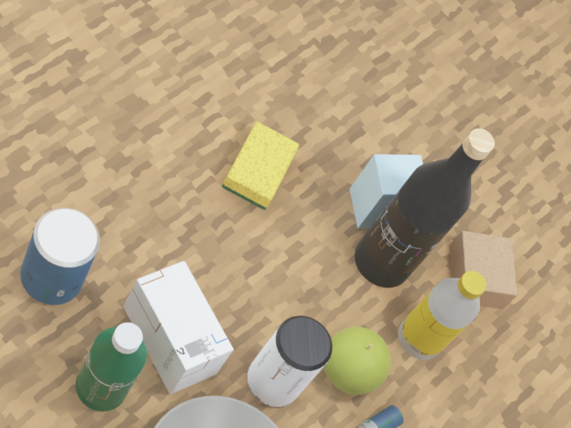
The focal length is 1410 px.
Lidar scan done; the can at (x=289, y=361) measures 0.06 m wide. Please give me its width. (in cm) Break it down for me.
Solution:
True span = 6.0 cm (your figure)
There's nothing to calculate: the width is 6.0 cm.
